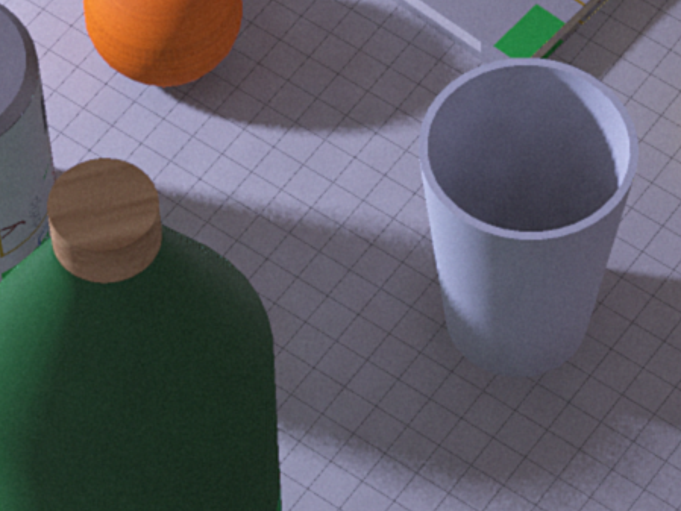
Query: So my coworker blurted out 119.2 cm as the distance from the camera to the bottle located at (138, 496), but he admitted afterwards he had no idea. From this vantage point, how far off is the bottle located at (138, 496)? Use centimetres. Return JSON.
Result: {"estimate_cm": 94.9}
